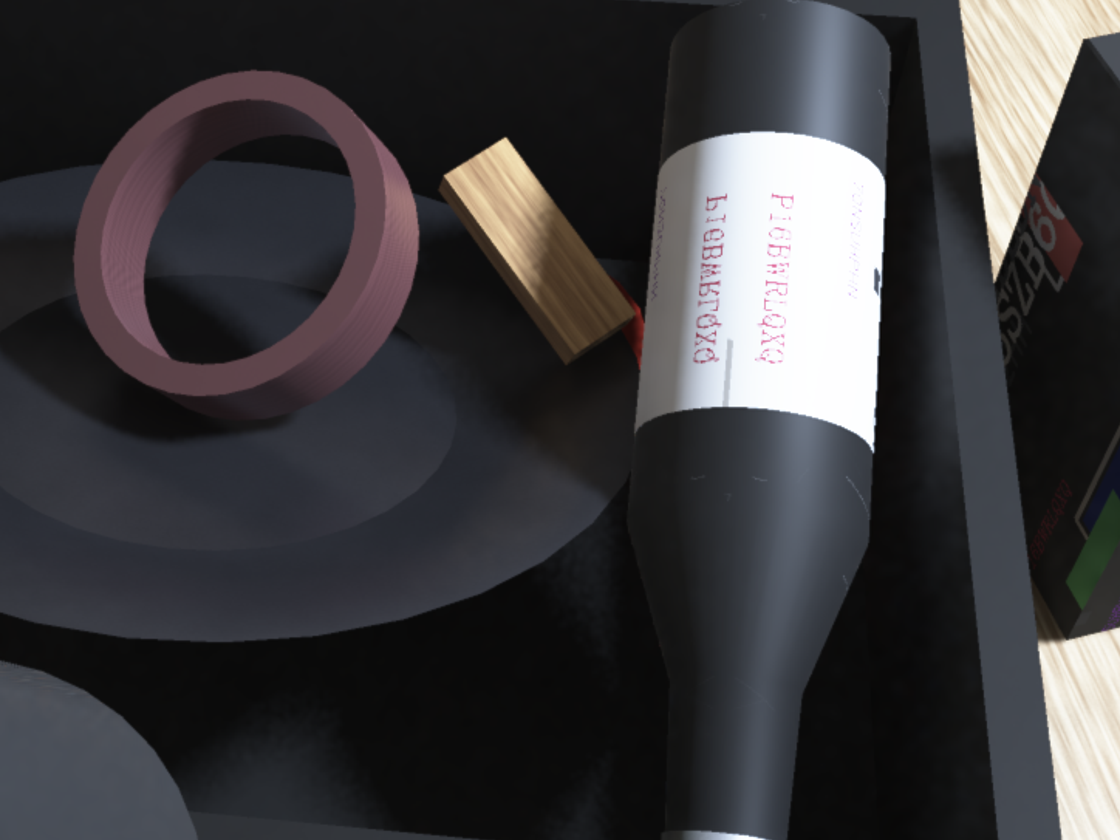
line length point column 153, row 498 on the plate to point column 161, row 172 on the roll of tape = 10.2 centimetres
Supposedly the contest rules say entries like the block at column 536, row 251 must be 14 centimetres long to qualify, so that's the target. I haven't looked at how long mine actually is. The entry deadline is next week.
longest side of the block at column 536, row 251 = 6.4 centimetres
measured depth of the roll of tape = 52.3 centimetres
